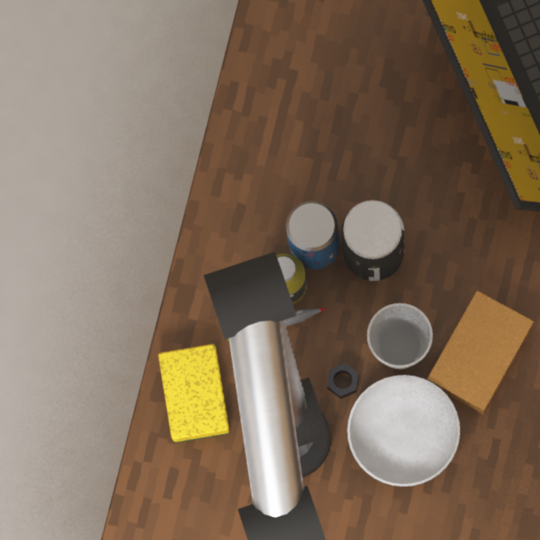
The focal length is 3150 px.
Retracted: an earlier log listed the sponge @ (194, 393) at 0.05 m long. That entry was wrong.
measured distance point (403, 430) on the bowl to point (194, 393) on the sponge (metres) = 0.28
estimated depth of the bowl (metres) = 4.09
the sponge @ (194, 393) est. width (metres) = 0.07
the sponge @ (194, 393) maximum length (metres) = 0.12
